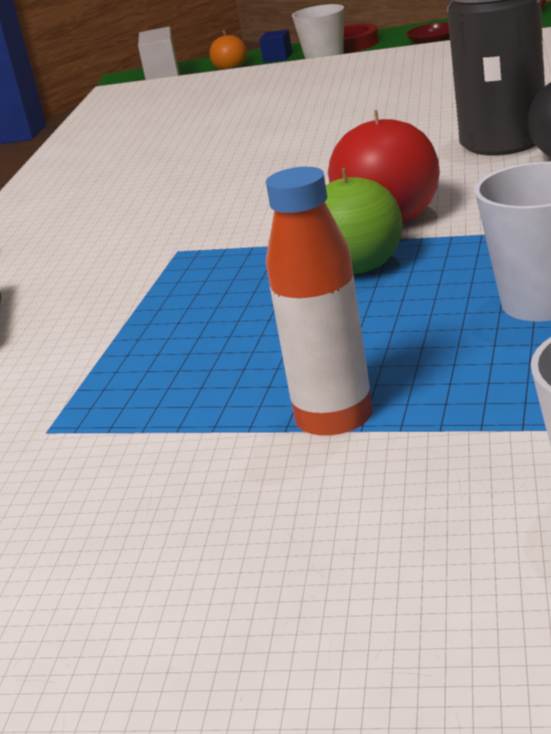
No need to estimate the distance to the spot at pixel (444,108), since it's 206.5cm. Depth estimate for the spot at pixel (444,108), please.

According to the information above, 206.5cm.

